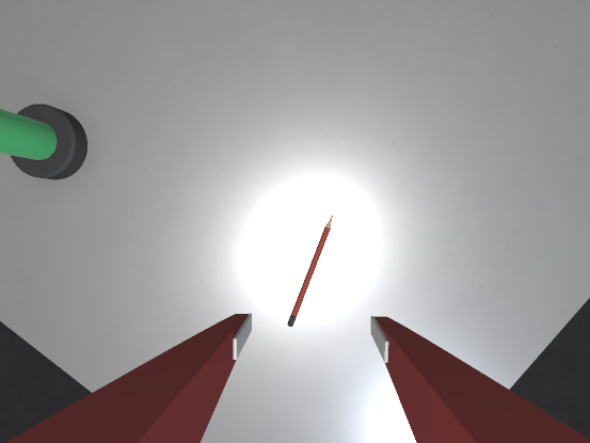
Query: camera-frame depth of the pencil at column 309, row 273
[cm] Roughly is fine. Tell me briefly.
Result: Close to 33 cm.
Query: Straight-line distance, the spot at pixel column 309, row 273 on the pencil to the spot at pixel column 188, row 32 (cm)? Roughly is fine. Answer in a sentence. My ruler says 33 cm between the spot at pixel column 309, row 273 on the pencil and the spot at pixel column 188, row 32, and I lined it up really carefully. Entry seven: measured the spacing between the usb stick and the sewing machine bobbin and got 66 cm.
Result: I get 33 cm.
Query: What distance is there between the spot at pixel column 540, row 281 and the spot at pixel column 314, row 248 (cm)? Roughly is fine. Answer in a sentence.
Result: It comes to 27 cm.
